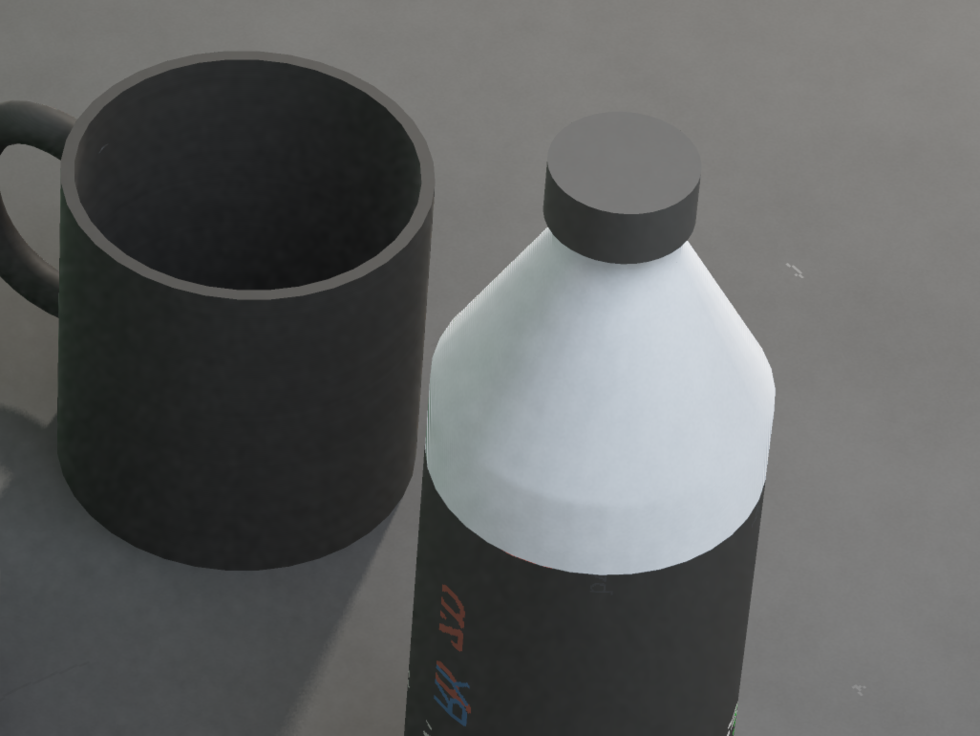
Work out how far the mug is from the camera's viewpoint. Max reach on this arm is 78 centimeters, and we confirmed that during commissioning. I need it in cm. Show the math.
Actual size ≈ 8.7 cm
Endpoints: (58, 355), (429, 263)
Size in the image = sqrt((429 - 58)^2 + (355 - 263)^2) = 382 px
Focal length ≈ 6080 px
Depth = focal length * actual size / size in the image = 6080 * 8.7 / 382 = 138.5 cm
